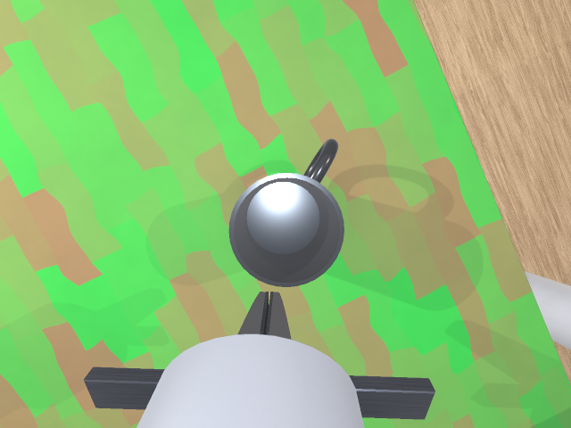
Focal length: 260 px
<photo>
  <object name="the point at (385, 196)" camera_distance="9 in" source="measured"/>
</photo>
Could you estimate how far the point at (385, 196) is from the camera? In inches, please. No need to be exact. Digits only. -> 9
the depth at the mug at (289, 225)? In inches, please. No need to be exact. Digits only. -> 9
